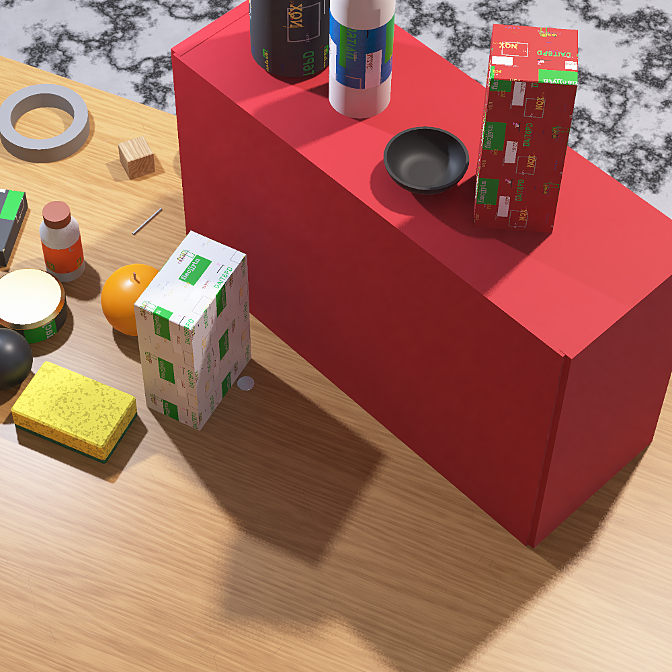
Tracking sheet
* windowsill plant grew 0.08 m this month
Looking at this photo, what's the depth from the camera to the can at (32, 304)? ~1.93 m
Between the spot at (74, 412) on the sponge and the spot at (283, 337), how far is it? ~0.25 m
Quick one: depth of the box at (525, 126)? ~1.51 m
